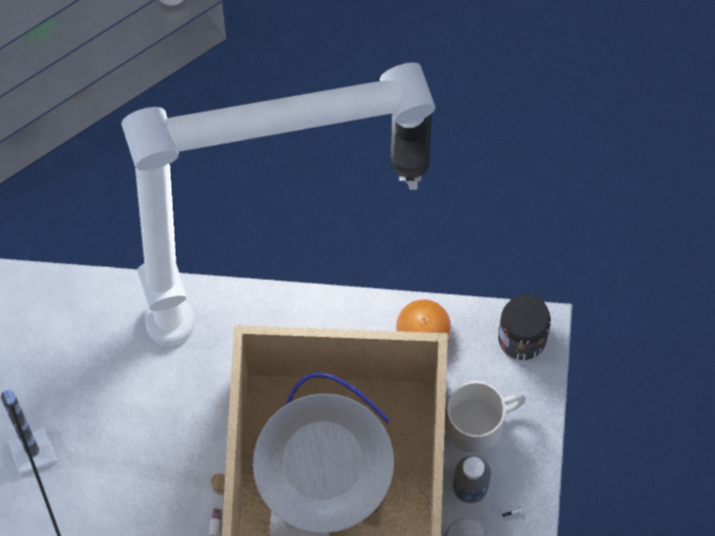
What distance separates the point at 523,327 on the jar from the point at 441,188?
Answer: The direct distance between the point at 523,327 on the jar and the point at 441,188 works out to 3.5 feet.
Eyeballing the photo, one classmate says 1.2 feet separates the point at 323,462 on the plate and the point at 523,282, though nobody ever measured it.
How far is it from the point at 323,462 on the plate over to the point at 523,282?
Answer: Measured point to point, the point at 323,462 on the plate and the point at 523,282 are 3.8 feet apart.
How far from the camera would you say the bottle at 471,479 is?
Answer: The range from the camera to the bottle at 471,479 is 13.1 feet.
